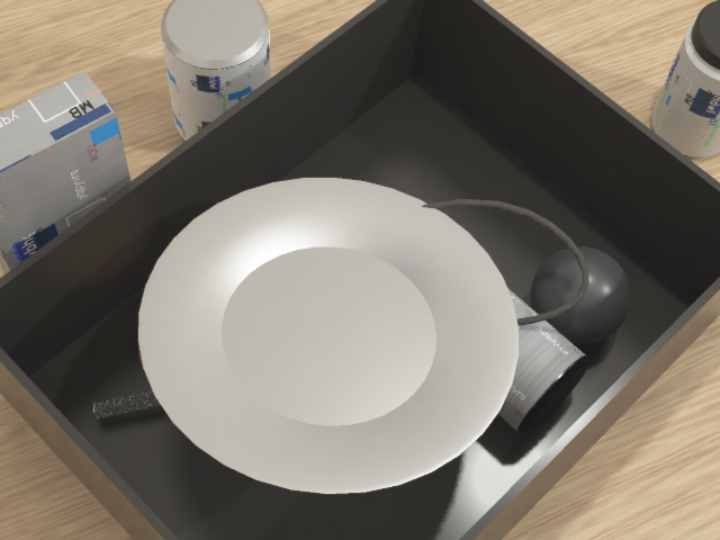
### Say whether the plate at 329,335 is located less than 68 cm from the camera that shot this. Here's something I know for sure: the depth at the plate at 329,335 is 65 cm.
Yes.

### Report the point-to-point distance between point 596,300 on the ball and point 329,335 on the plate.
~16 cm.

